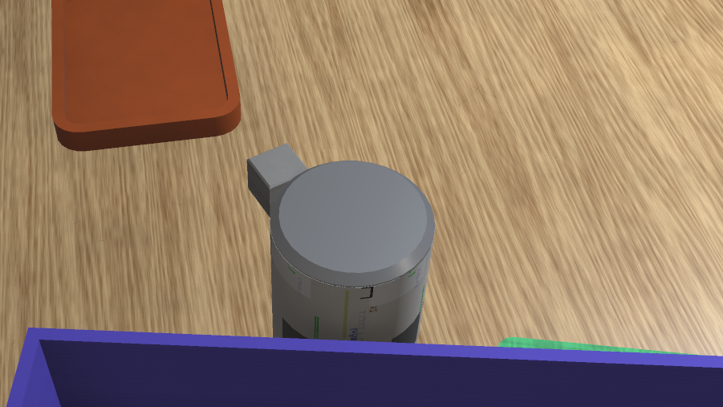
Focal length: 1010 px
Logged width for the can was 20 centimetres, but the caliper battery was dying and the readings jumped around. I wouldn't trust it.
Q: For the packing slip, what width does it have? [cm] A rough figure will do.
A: 7
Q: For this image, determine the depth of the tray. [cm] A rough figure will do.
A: 68
